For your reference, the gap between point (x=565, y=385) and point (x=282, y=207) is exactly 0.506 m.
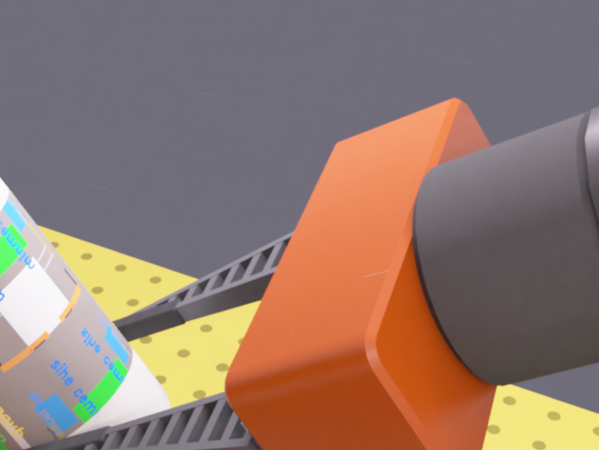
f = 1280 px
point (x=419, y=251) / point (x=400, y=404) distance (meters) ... 0.042
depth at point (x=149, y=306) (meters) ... 0.442
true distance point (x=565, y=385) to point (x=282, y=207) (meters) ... 0.506
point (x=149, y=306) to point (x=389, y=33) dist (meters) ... 1.916
